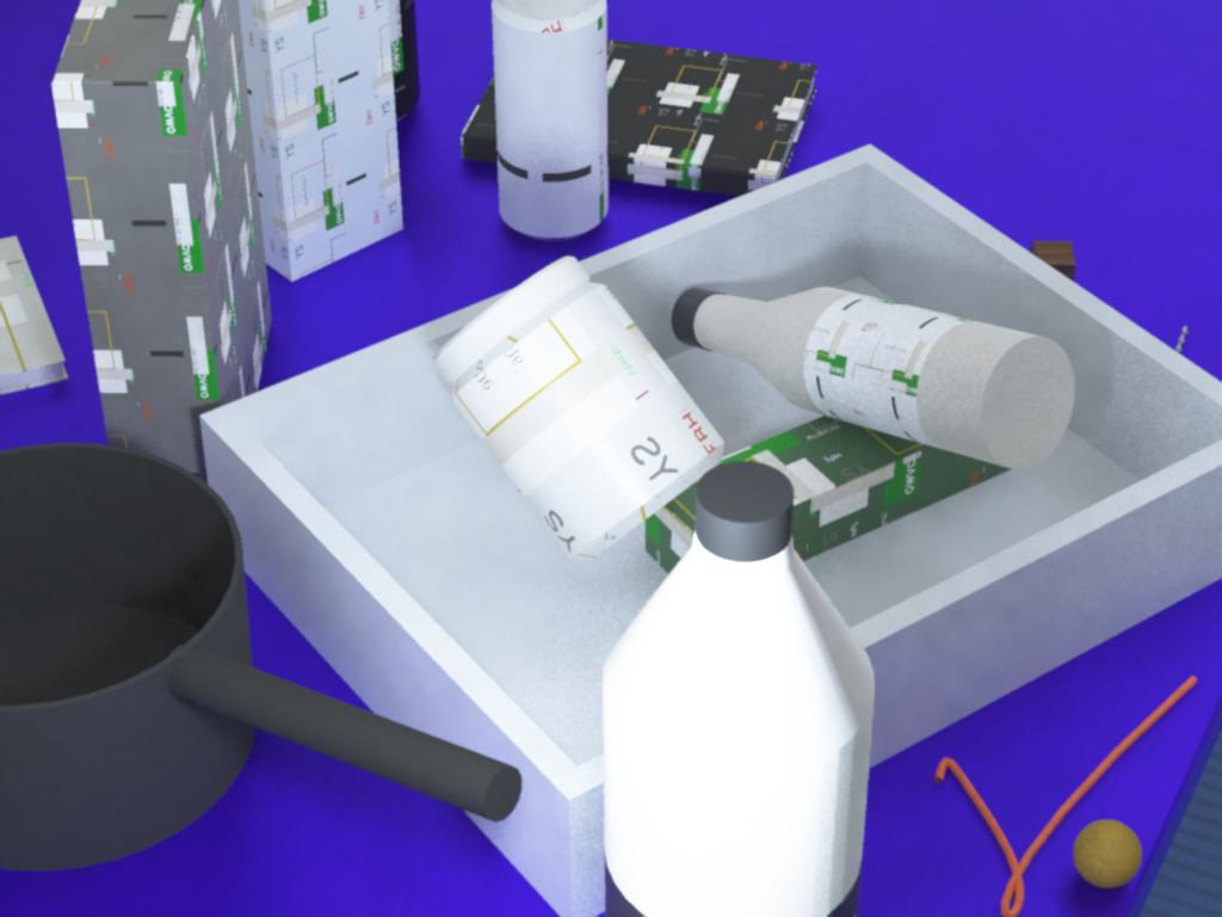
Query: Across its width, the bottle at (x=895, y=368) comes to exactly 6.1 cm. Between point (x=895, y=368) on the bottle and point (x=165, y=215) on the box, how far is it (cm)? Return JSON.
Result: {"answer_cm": 34.8}
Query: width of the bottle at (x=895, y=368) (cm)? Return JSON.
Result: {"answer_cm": 6.1}
